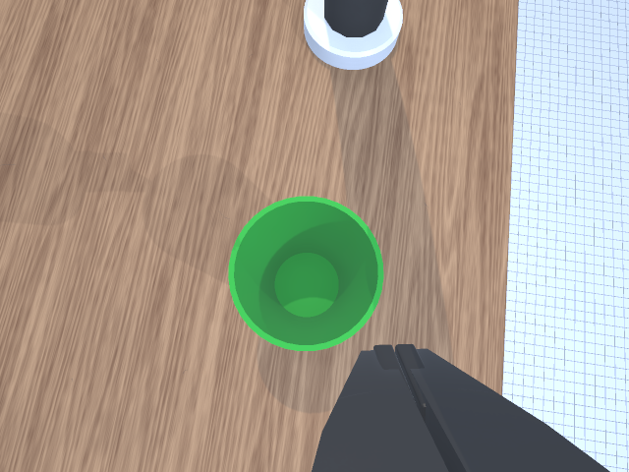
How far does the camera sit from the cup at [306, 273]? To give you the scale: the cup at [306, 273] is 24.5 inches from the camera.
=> 24.5 inches.
